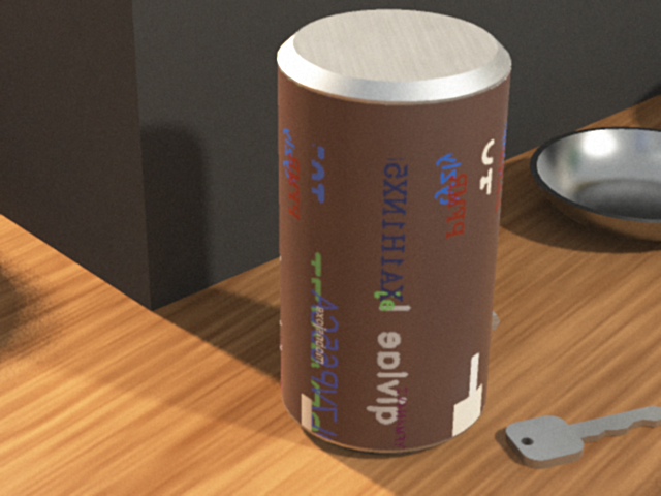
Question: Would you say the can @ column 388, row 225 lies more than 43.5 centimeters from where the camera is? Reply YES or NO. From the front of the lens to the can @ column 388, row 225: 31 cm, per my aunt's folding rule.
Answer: NO.

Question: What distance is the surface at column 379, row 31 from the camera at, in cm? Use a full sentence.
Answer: The distance between the lens and the surface at column 379, row 31 is 32.5 centimeters.

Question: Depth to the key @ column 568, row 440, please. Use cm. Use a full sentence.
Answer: The distance from the camera to the key @ column 568, row 440 is 34.6 centimeters.

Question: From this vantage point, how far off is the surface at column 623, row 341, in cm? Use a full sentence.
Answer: The z-distance from the camera to the surface at column 623, row 341 is 39.2 centimeters.

